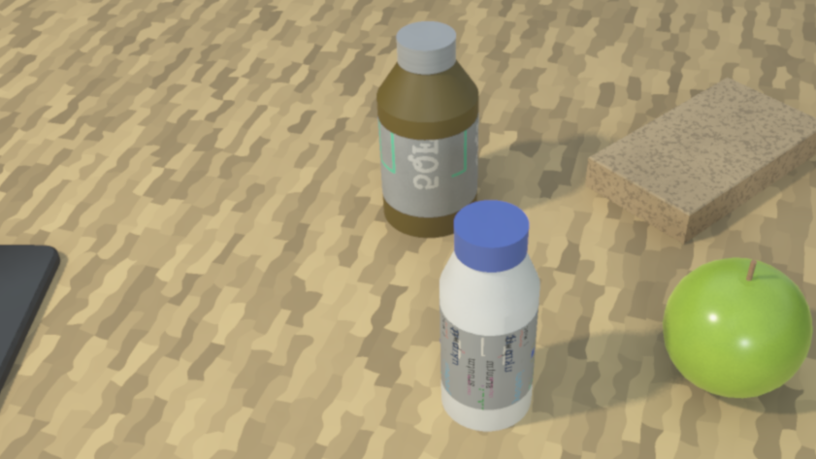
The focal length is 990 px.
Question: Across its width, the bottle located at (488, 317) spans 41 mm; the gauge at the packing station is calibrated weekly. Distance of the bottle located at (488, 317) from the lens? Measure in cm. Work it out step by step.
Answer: Real size ≈ 4.1 cm (given)
Edges: (440, 315), (538, 315)
Apparent size = 538 - 440 = 98 px
Depth = focal length · real size / apparent size = 990 · 4.1 / 98 = 41.4 cm
